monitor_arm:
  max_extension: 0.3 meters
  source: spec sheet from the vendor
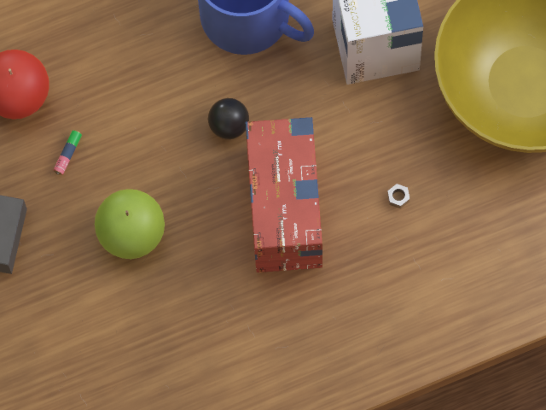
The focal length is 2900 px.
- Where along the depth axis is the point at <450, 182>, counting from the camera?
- 2.8 meters
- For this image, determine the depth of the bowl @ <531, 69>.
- 2.8 meters
